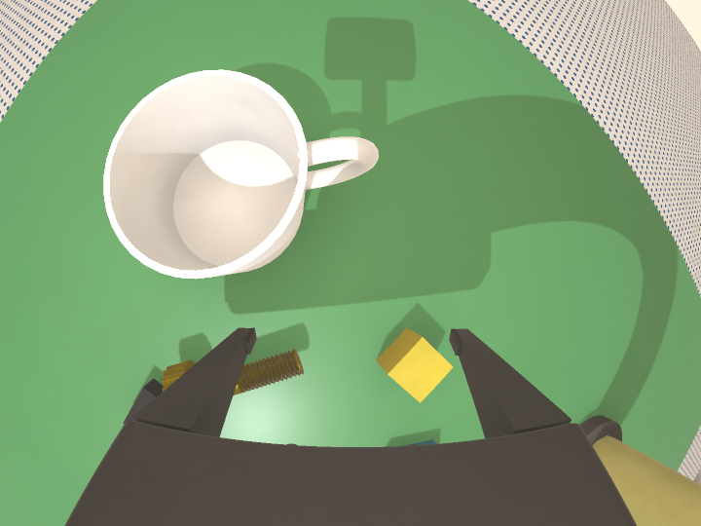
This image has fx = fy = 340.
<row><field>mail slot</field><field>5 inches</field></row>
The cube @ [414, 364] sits 7 inches from the camera.
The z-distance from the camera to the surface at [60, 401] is 7 inches.
